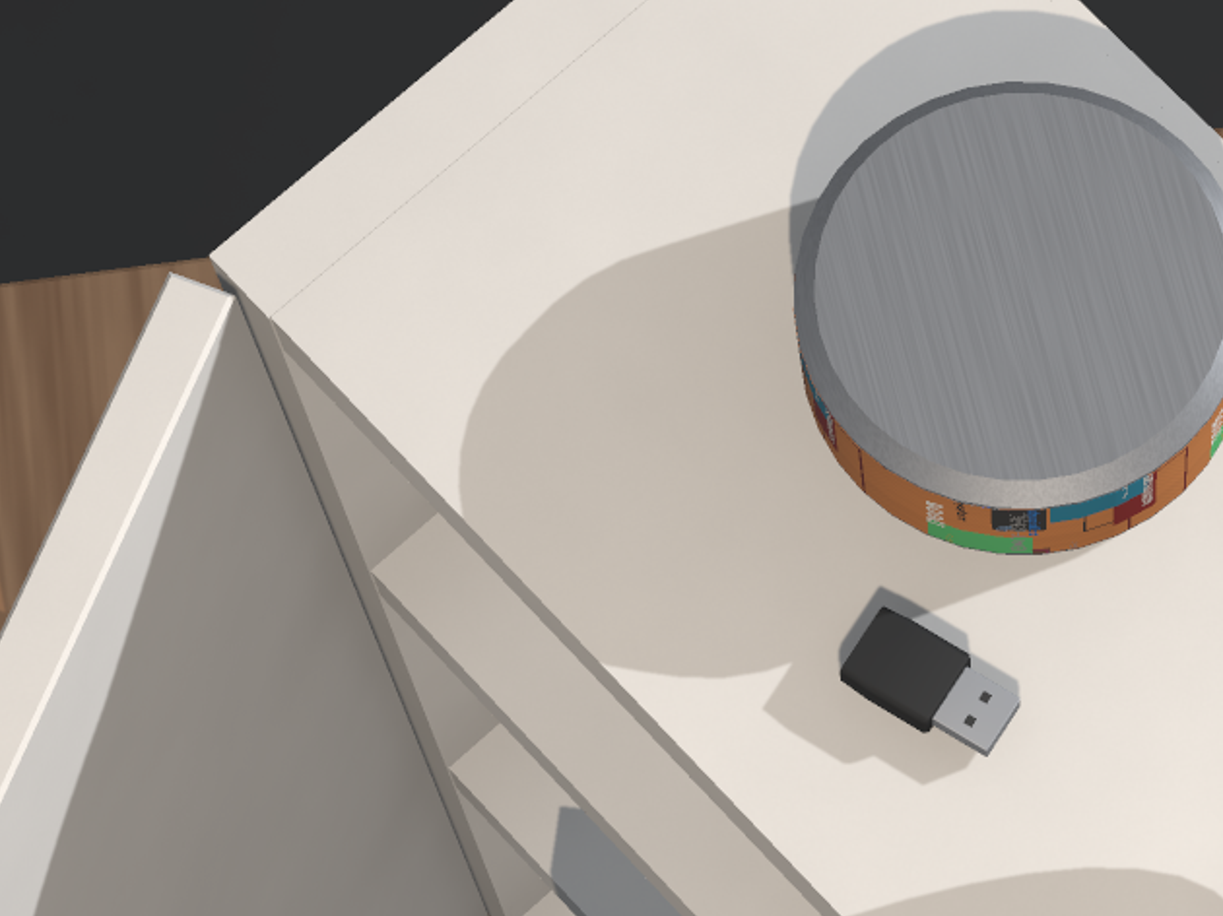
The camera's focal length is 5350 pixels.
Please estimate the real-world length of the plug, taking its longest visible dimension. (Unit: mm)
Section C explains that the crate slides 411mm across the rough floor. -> 31mm.
